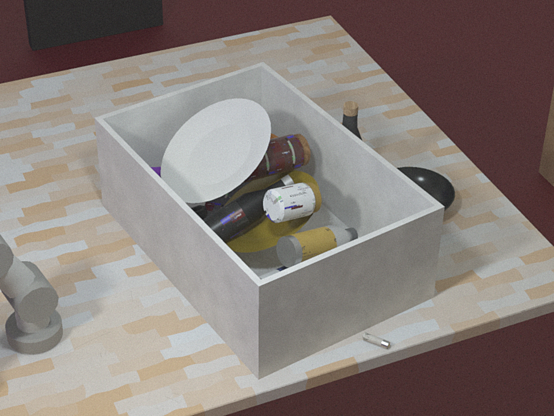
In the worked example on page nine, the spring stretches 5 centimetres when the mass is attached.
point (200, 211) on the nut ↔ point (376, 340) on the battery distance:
48 centimetres
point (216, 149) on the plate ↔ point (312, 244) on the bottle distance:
30 centimetres
